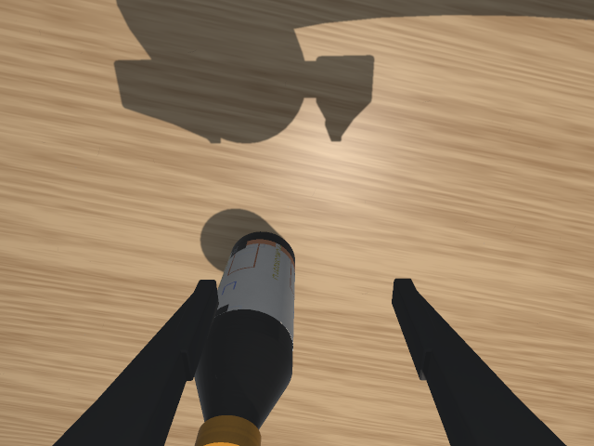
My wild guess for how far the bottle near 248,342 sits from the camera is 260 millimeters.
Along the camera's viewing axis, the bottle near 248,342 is 195 millimeters out.
